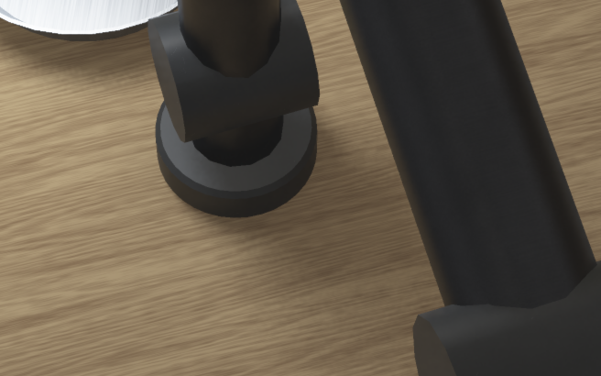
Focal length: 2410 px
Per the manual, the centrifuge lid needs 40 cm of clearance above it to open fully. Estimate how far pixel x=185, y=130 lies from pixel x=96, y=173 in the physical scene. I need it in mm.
146mm
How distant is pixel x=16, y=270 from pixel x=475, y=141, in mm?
756mm
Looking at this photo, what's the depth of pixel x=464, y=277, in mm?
1035mm
